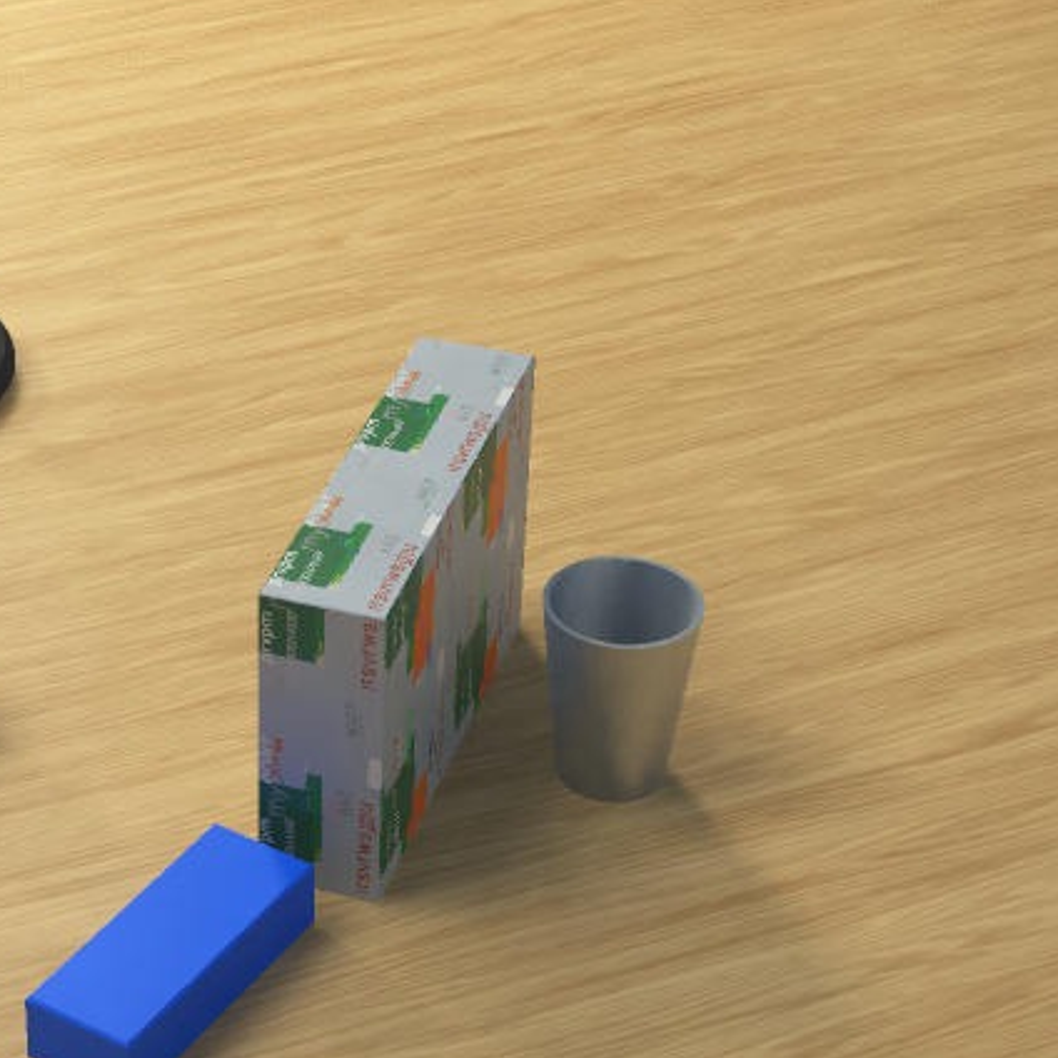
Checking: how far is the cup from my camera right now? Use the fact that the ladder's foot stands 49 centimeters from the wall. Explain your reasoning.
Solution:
Actual size ≈ 6.3 cm
Endpoints: (549, 684), (688, 673)
Size in the image = √((688 - 549)² + (684 - 673)²) = 139 px
Focal length ≈ 3290 px
Depth = focal length × actual size / size in the image = 3290 × 6.3 / 139 = 149.1 cm
